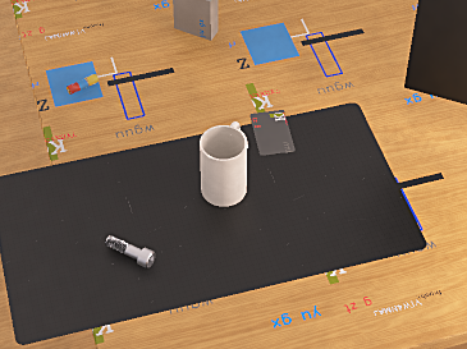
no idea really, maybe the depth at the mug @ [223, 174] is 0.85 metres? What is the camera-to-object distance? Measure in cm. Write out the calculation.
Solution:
Physical span ~ 11.6 cm
Edge pixels: (223, 125), (223, 206)
Span in the image = 206 - 125 = 81 px
Focal length ~ 1110 px
Depth = focal length * physical span / span in the image = 1110 * 11.6 / 81 = 159.0 cm
